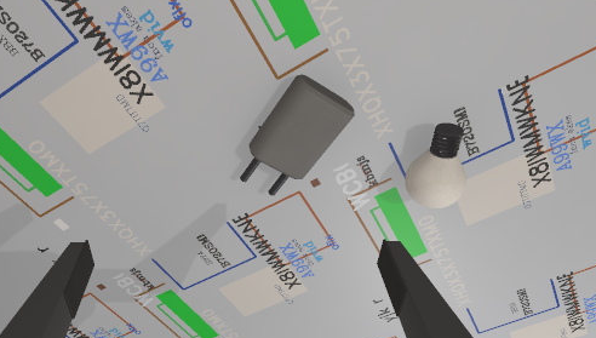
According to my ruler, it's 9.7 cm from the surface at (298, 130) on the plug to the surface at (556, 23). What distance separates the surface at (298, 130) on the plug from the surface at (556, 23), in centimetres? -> 9.7
